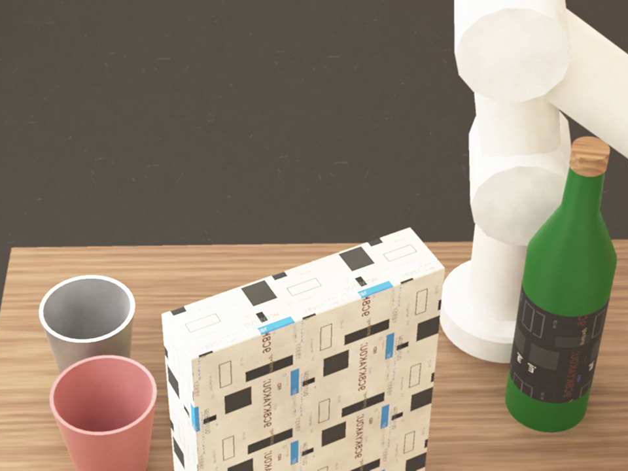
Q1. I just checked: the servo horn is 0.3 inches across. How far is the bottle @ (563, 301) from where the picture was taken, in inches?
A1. 48 inches

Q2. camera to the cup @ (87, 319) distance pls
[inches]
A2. 53.5 inches

